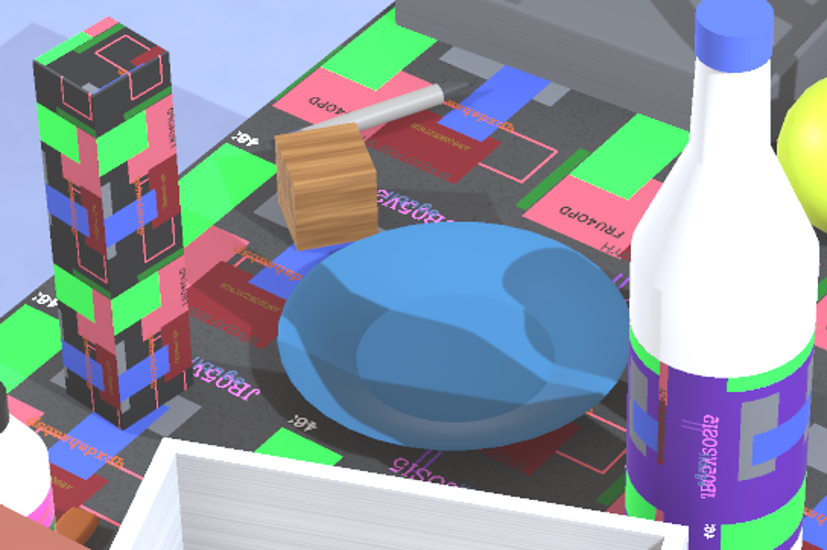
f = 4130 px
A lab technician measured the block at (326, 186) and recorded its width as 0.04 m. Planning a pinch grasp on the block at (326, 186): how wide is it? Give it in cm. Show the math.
Physical size = 4.0 cm (from the question)
No estimate is needed, so the answer is 4.0 cm.
